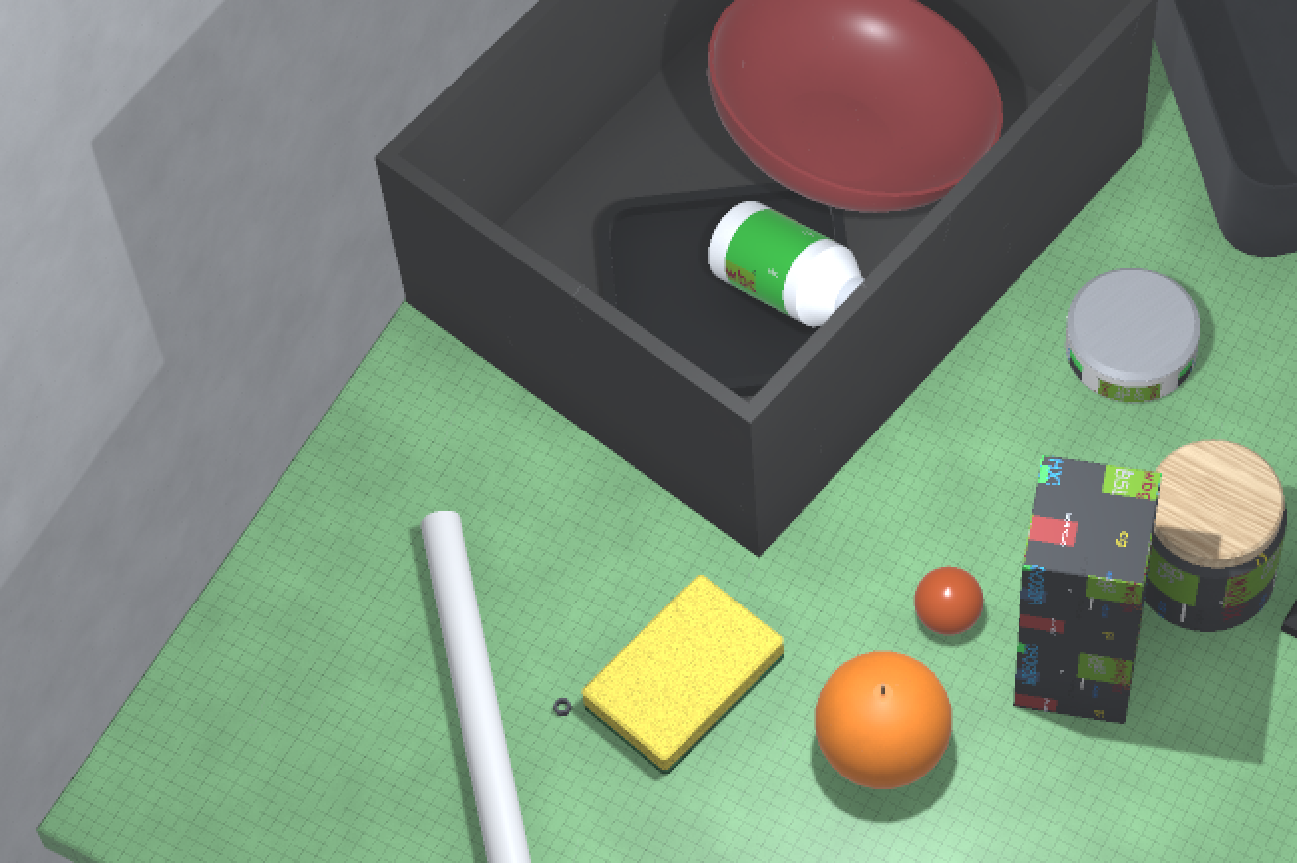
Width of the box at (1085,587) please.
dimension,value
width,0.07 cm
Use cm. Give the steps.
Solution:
0.07 cm can't be right, so I'll go by the picture.
Depth ≈ 206.4 cm
Endpoints: (1022, 580), (1142, 598)
Size in pixels = √((1142 − 1022)² + (598 − 580)²) = 121 px
Focal length ≈ 3610 px
Physical size = depth × size in pixels / focal length = 206.4 × 121 / 3610 = 6.9 cm
